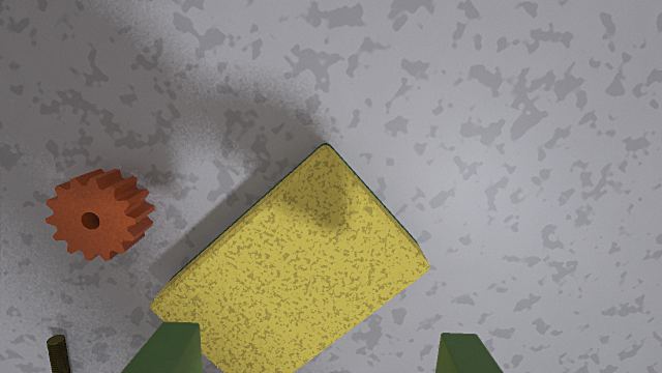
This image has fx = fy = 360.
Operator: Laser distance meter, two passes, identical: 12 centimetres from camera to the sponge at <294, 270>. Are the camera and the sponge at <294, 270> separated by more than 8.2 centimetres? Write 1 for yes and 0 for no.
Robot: 1
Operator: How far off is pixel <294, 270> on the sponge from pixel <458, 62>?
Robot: 8.8 centimetres
